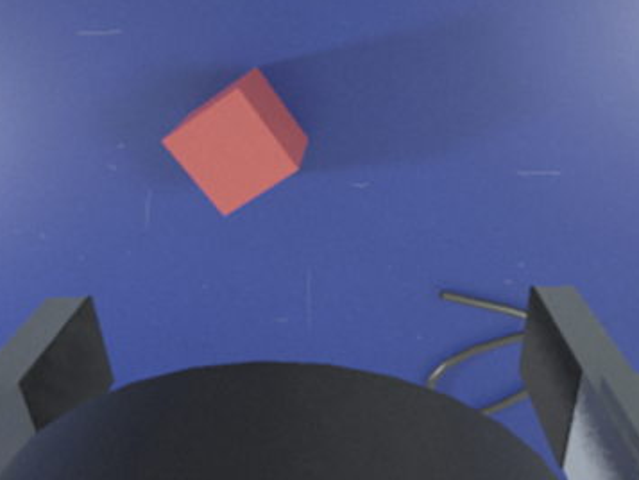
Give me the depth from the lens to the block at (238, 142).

267 millimetres

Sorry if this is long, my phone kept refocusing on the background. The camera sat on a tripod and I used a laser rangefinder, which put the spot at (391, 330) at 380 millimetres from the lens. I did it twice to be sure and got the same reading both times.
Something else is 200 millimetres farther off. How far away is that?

580 millimetres

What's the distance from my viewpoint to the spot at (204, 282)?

374 millimetres

